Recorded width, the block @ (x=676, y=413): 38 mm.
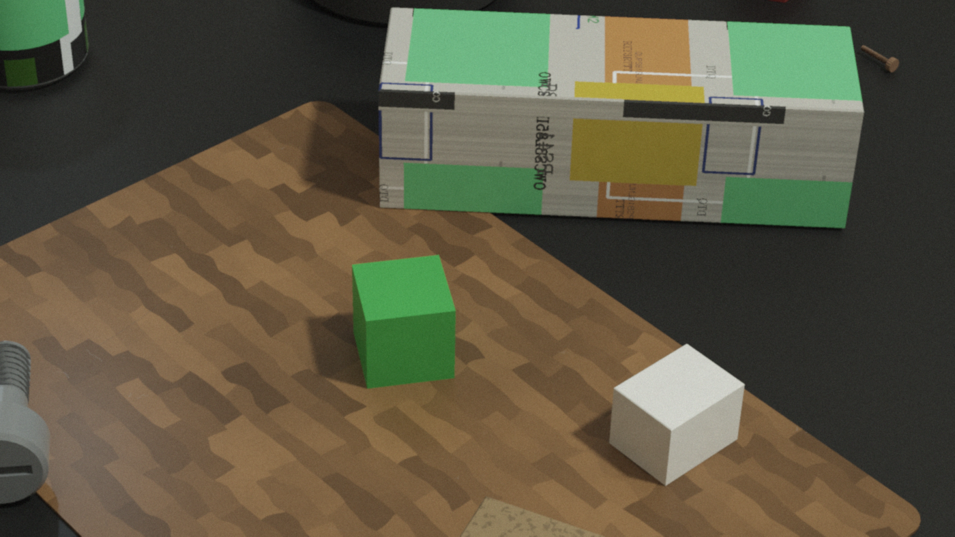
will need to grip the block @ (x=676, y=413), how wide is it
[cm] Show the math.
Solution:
Real size = 3.8 cm (given)
So the width is 3.8 cm.
